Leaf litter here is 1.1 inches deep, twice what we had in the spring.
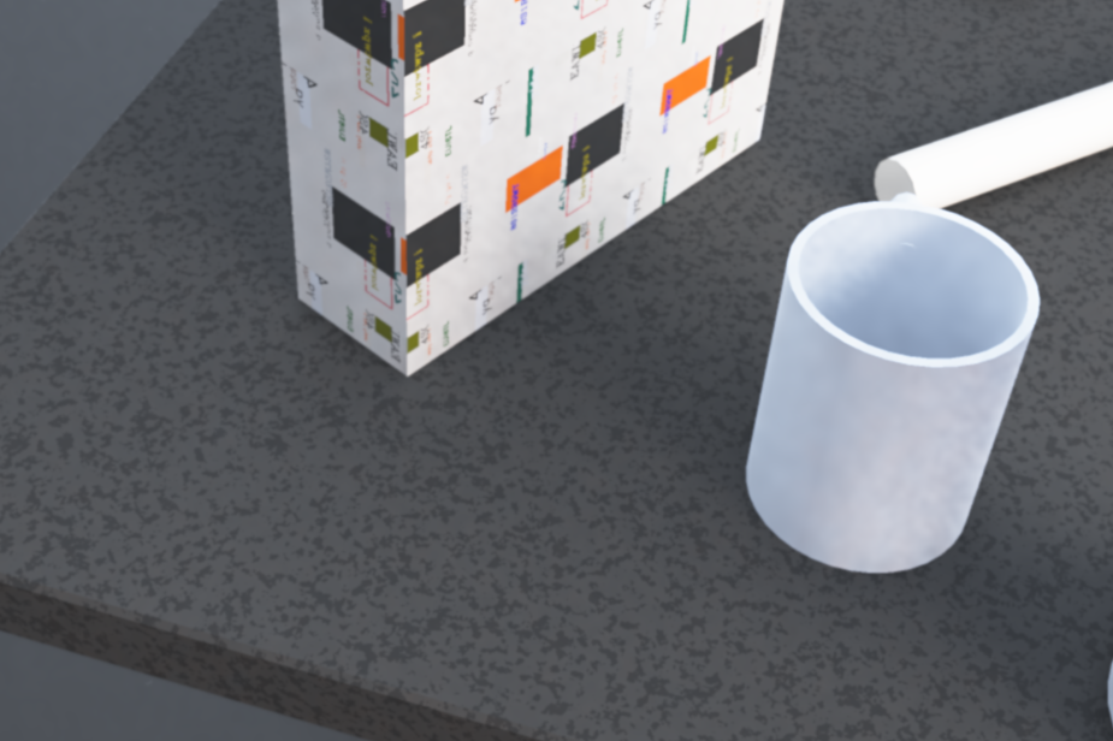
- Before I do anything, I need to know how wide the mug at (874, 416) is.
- 2.7 inches
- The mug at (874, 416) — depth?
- 18.4 inches
